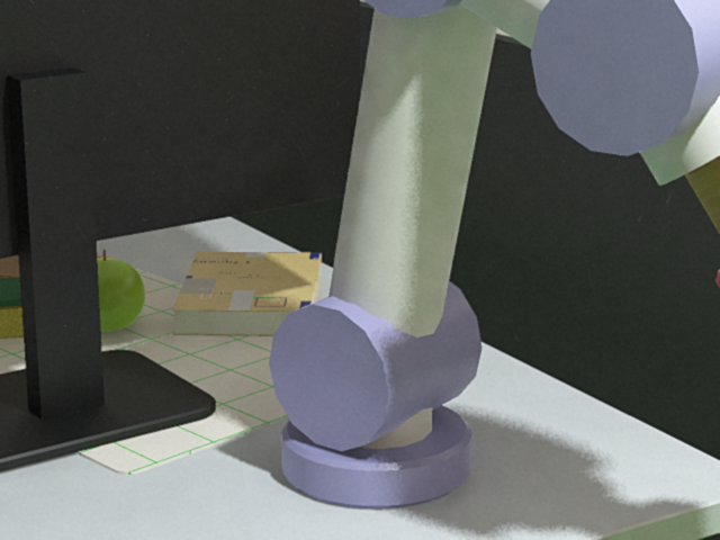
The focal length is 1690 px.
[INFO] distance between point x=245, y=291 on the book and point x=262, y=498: 401 millimetres
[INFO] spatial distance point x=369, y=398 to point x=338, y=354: 38 millimetres
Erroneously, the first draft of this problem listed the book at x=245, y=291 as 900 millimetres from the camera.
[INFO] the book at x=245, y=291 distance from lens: 1591 millimetres
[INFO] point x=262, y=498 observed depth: 1219 millimetres
